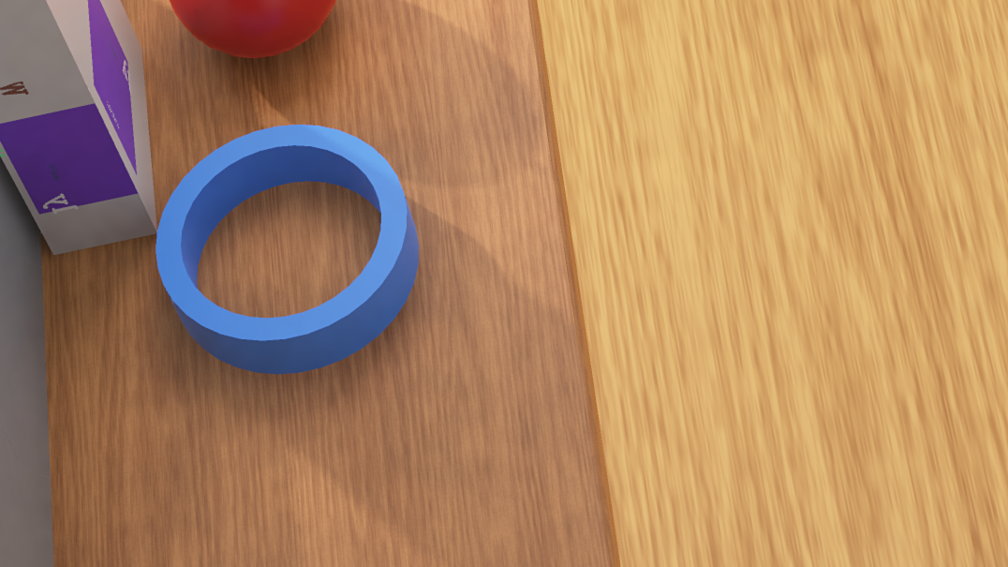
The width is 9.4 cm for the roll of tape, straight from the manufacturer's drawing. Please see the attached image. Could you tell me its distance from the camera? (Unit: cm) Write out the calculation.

Physical size = 9.4 cm (from the question)
Edges: (168, 295), (407, 203)
Apparent size = √((407 − 168)² + (295 − 203)²) = 256 px
Focal length ≈ 2880 px
Depth = focal length × physical size ÷ apparent size = 2880 × 9.4 ÷ 256 = 105.8 cm
